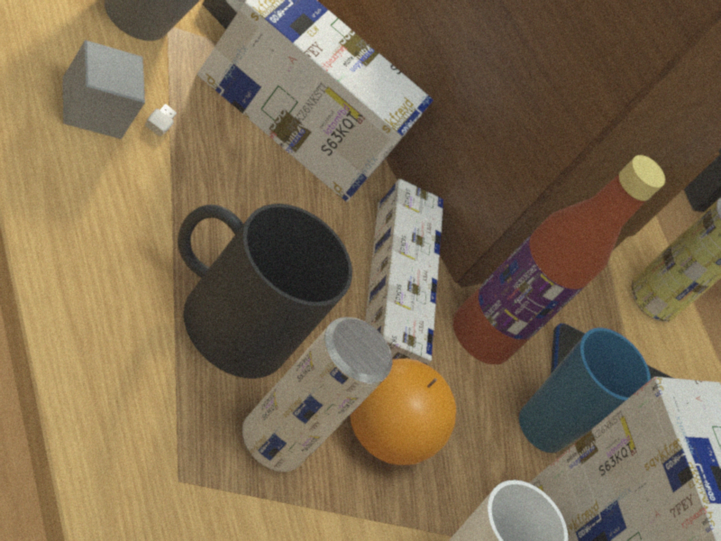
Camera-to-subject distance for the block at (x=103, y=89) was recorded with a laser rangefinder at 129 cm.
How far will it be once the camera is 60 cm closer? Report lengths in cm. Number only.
69
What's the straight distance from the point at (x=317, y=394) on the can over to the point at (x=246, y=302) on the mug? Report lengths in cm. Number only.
10
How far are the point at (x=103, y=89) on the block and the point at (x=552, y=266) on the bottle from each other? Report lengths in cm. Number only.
37
